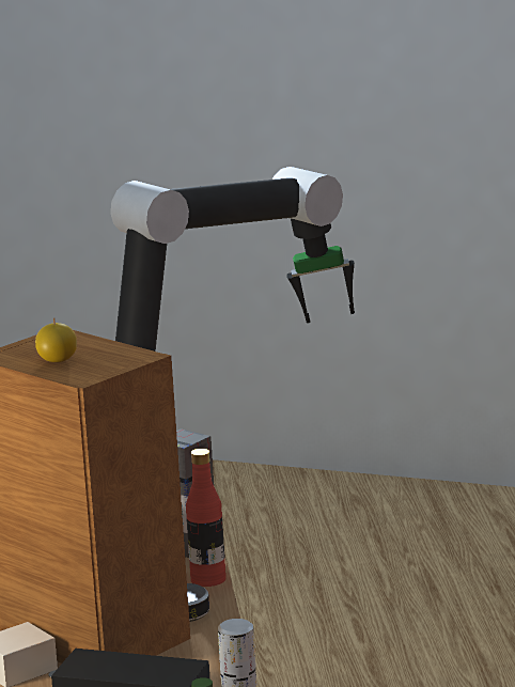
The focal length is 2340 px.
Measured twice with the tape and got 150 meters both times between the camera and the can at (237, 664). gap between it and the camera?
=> That 150 meters doesn't fit this picture. I'd estimate 3.44 meters.
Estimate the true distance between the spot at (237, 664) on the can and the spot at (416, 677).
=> 2.1 meters
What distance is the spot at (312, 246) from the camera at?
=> 4.35 meters
